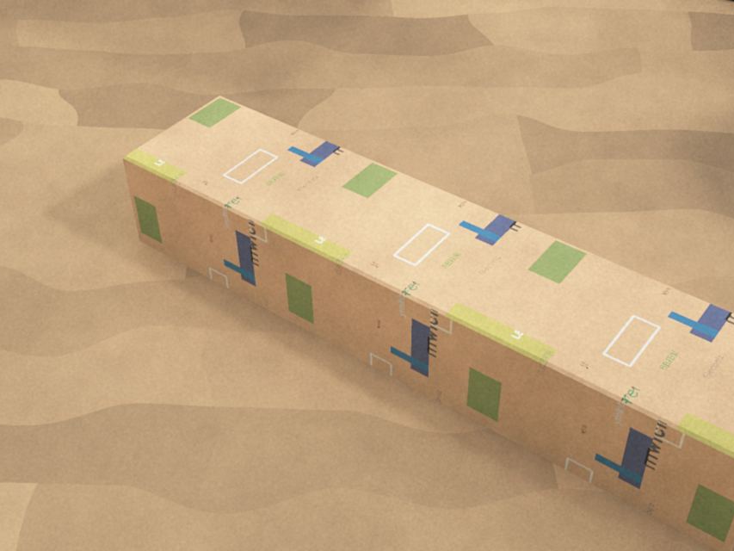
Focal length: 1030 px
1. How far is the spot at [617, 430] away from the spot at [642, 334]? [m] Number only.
0.026
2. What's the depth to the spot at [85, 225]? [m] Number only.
0.348
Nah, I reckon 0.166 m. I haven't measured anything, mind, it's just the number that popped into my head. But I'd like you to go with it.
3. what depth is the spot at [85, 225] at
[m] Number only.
0.348
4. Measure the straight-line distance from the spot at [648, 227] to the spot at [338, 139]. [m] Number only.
0.117
